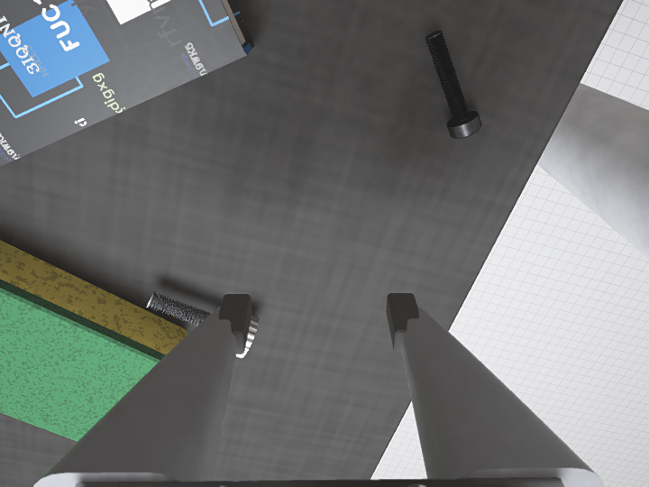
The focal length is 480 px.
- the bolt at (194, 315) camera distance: 20 cm.
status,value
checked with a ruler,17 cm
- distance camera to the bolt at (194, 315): 17 cm.
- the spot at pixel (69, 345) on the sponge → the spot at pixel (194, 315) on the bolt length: 4 cm.
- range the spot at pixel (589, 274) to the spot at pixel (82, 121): 108 cm.
